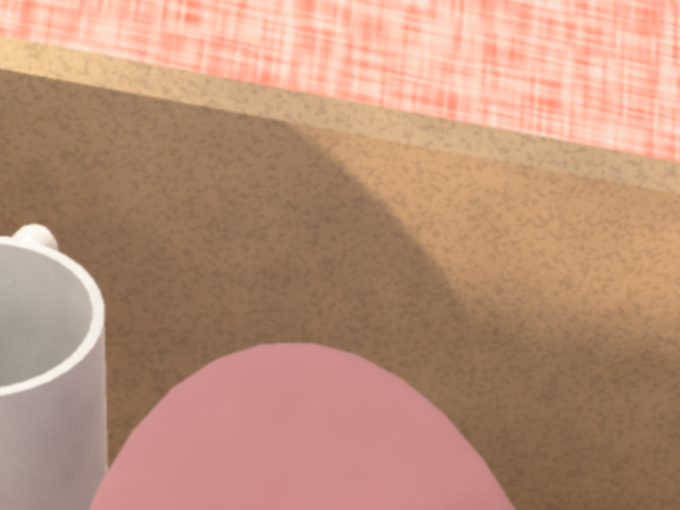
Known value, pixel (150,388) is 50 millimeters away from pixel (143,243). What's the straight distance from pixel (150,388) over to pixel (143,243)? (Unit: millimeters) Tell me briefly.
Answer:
50 millimeters
